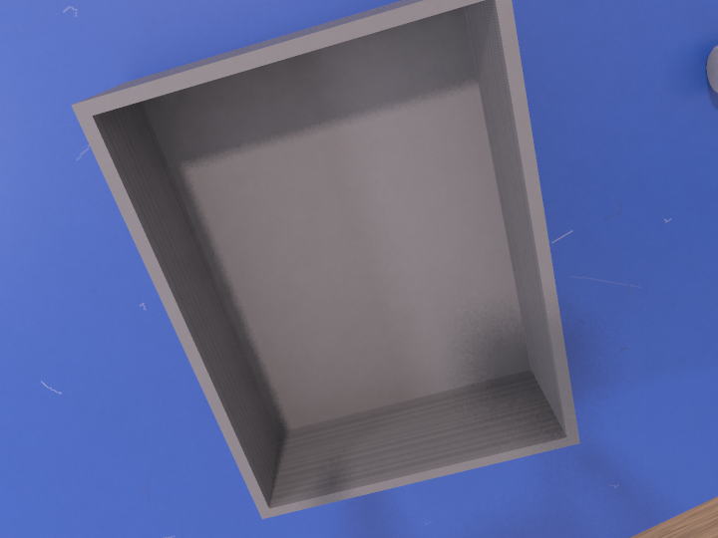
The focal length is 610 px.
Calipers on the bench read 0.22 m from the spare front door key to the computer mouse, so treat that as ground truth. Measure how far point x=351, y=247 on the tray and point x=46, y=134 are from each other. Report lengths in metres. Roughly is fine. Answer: 0.12
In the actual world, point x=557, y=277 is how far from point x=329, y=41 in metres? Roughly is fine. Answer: 0.14
